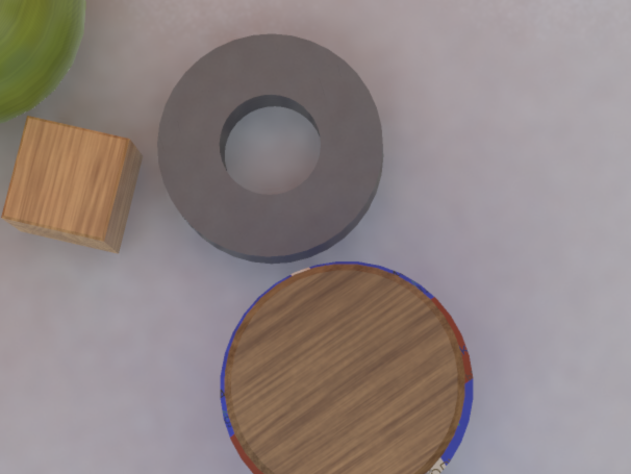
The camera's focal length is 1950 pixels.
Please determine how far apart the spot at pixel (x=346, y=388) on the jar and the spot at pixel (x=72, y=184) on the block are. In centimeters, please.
12.9 cm
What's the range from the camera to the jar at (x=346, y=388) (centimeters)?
52 cm
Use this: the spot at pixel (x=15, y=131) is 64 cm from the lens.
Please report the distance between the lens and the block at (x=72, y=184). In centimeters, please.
60.3 cm
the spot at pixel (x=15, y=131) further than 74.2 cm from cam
No
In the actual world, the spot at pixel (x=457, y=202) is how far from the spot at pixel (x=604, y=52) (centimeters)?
6.9 cm
